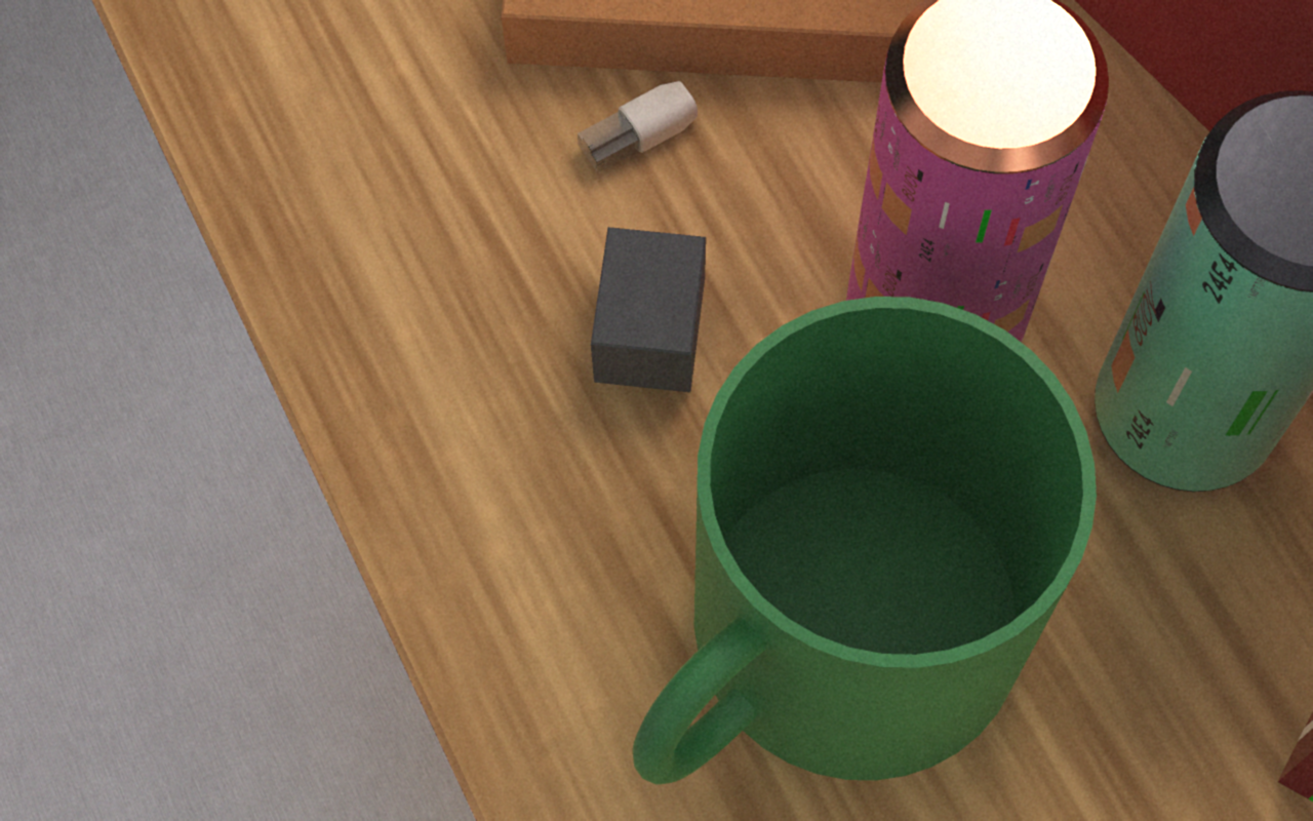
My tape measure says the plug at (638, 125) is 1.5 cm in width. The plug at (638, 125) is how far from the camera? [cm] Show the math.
Real span ≈ 1.5 cm, as given
Opposite edges: (625, 103), (649, 147)
Span in pixels = √((649 − 625)² + (147 − 103)²) = 50 px
Focal length ≈ 2070 px
Distance = focal length × real span ÷ span in pixels = 2070 × 1.5 ÷ 50 = 62.1 cm
